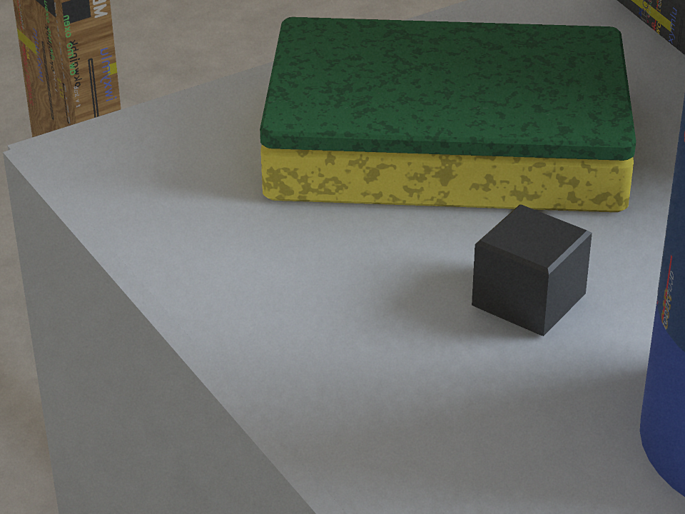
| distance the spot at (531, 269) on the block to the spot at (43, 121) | 143.2 centimetres |
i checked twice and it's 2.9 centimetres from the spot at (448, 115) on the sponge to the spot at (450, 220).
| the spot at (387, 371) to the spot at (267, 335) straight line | 3.3 centimetres |
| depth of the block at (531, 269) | 40 centimetres |
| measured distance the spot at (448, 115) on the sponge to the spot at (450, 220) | 2.9 centimetres |
